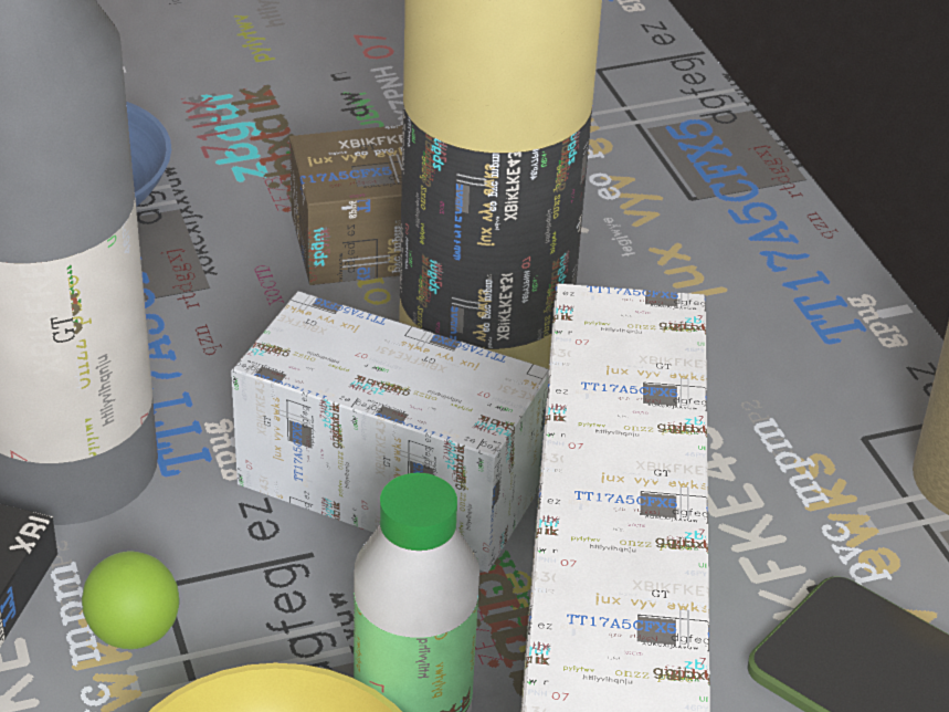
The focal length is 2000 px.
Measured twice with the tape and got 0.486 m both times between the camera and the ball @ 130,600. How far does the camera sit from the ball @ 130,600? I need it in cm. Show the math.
Depth ≈ 48.6 cm (given)
Answer: 48.6 cm
